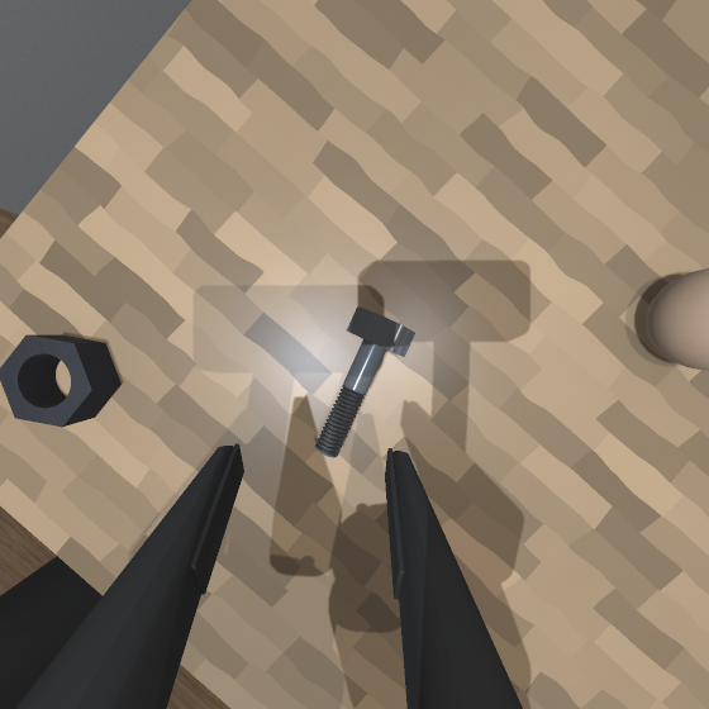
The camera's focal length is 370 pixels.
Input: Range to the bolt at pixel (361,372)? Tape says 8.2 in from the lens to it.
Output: 8.2 in
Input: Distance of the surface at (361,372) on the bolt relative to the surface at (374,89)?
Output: about 6.8 in
